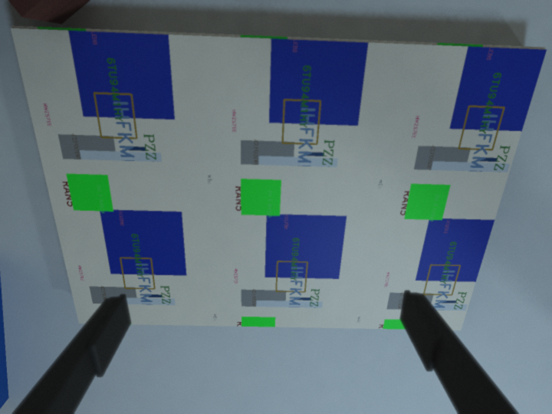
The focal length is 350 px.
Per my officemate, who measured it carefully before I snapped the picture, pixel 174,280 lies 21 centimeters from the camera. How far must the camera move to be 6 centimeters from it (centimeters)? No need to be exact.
15
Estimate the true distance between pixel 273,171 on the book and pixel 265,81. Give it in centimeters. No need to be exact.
4
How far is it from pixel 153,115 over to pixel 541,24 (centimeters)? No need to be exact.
20
